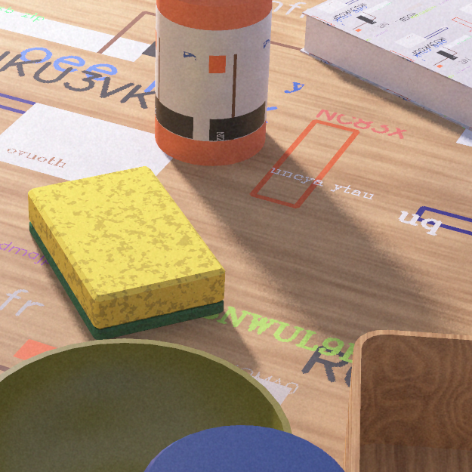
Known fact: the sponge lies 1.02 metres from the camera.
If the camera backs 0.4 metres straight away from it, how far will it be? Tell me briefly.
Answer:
That comes to 1.42 metres.
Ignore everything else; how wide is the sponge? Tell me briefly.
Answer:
0.09 metres
